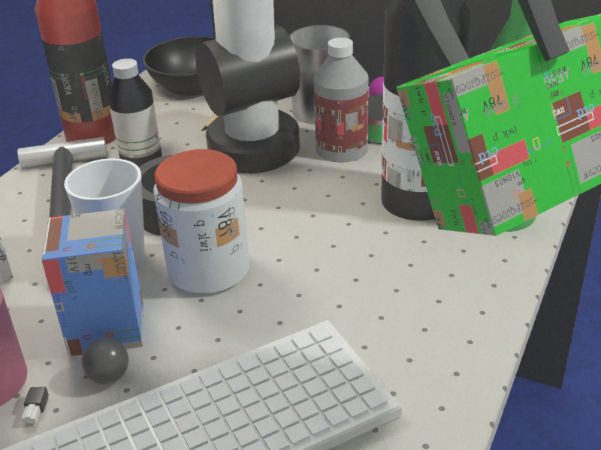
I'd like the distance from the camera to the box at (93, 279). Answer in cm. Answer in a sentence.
The z-distance from the camera to the box at (93, 279) is 76 cm.
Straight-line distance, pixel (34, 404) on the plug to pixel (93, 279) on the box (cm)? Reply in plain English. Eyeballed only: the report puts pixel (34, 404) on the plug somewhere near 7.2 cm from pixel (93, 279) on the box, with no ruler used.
Straight-line distance, pixel (34, 404) on the plug to pixel (93, 279) on the box: 12.2 cm.
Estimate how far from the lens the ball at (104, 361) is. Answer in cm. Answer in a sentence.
The ball at (104, 361) has a depth from the camera of 75.2 cm.
